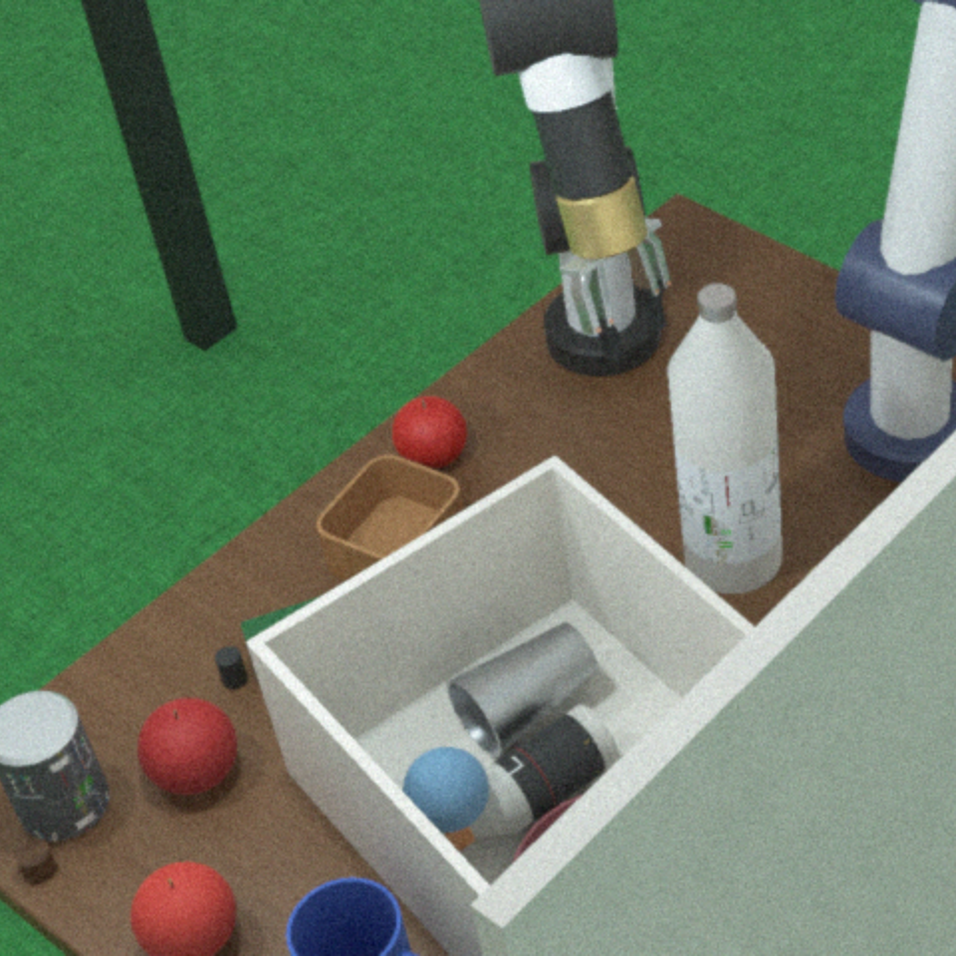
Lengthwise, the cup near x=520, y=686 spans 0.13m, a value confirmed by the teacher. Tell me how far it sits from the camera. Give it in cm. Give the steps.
Real span = 13.0 cm (from the question)
Edge pixels: (465, 725), (580, 633)
Apparent span = √((580 − 465)² + (725 − 633)²) = 147 px
Focal length ≈ 2120 px
Depth = focal length × real span ÷ apparent span = 2120 × 13.0 ÷ 147 = 187.5 cm
